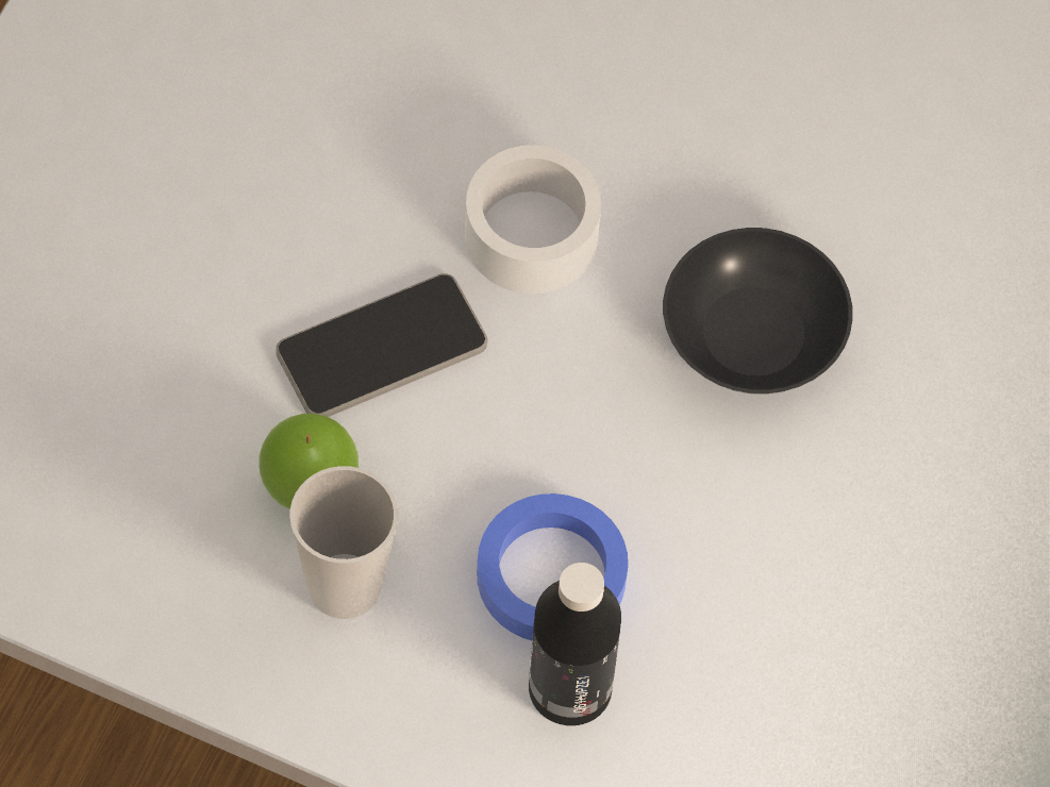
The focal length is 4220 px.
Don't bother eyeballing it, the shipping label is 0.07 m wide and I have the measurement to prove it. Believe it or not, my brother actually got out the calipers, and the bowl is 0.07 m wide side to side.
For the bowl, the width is 0.07 m.
